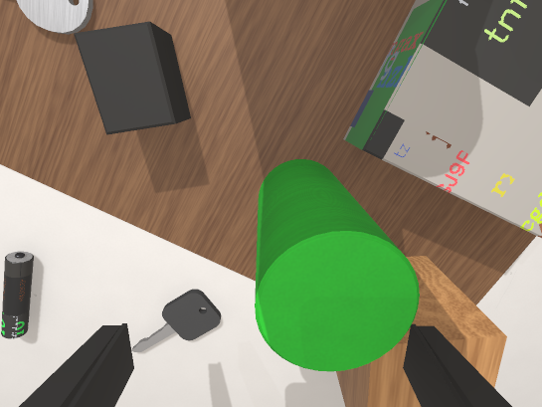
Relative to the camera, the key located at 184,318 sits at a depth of 6.7 inches.
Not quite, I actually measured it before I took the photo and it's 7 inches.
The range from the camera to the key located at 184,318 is 7 inches.
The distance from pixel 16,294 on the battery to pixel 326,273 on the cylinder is 6.5 inches.
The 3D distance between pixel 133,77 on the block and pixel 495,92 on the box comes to 5.1 inches.
